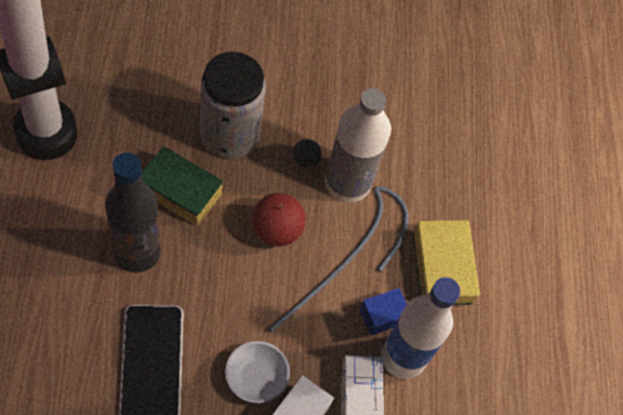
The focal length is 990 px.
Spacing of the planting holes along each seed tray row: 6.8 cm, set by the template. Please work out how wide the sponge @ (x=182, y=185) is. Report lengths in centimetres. Probably around 6.8 cm.
